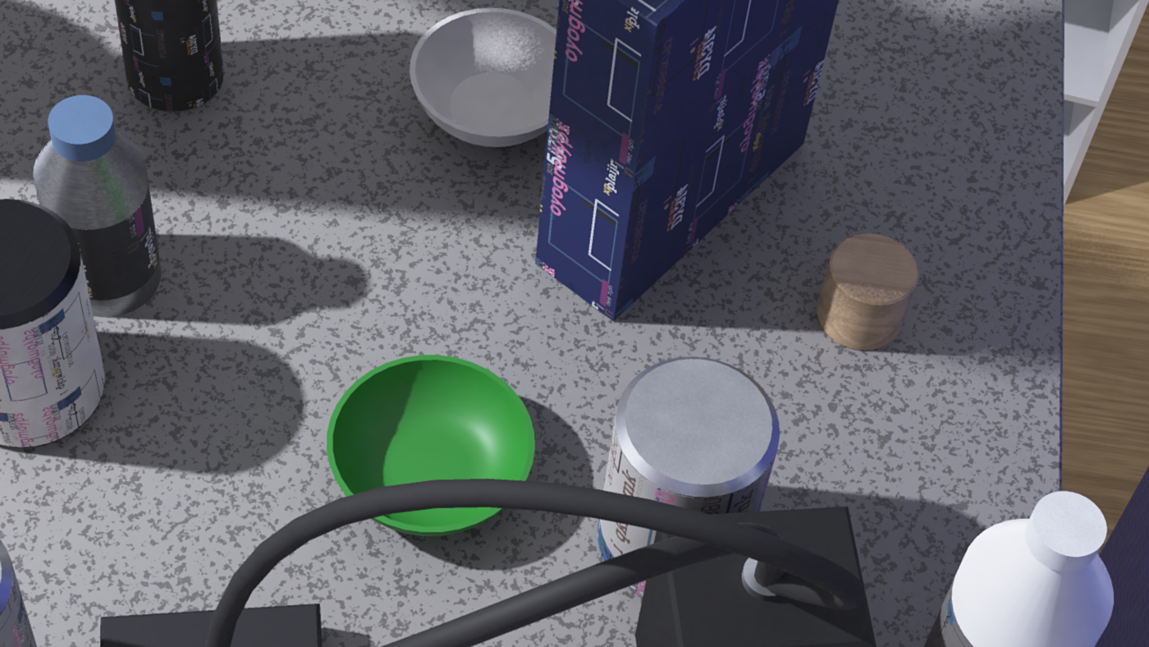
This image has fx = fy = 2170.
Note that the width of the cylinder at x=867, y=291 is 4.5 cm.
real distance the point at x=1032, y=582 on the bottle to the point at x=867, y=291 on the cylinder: 24.9 cm.
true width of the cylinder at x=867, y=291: 4.5 cm.
